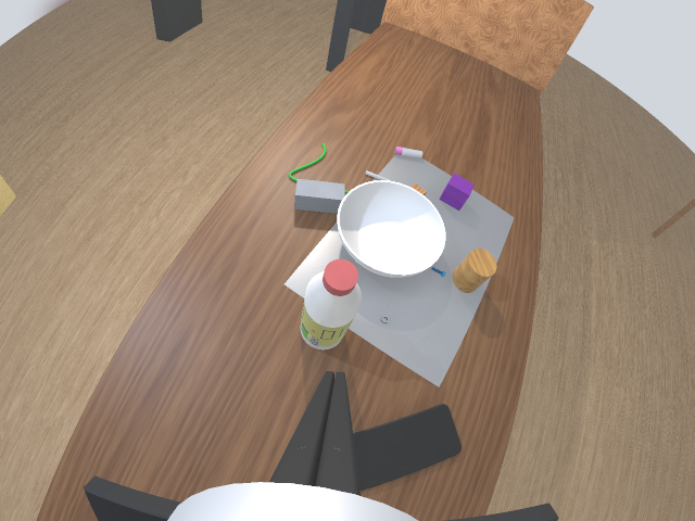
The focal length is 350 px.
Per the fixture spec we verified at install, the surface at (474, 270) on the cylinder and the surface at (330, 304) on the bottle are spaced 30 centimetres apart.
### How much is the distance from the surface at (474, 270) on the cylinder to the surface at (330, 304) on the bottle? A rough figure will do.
30 centimetres.

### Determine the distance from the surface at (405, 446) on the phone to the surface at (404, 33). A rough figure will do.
135 centimetres.

